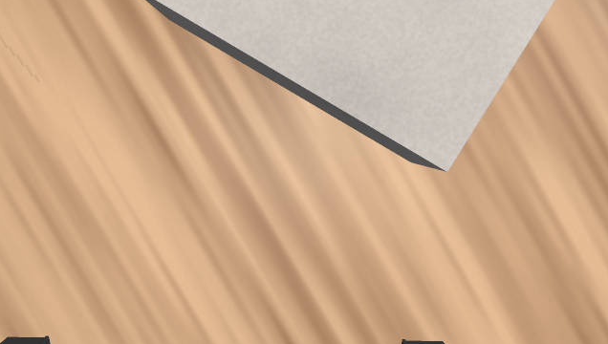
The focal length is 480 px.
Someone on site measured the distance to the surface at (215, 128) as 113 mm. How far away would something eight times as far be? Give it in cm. Going by the figure you gave, it's 90.4 centimeters.
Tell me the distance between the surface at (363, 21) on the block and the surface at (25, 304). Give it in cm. 10.4 centimeters
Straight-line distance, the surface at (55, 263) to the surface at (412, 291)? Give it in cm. It comes to 8.7 centimeters.
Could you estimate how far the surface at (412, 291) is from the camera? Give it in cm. The depth is 11.6 centimeters.
